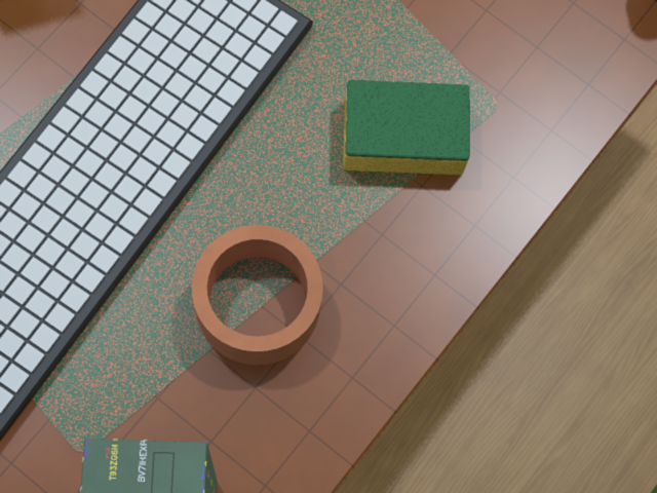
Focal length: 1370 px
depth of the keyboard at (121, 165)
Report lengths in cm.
about 108.8 centimeters
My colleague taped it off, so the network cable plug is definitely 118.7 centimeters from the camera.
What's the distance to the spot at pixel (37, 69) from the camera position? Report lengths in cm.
about 112.9 centimeters
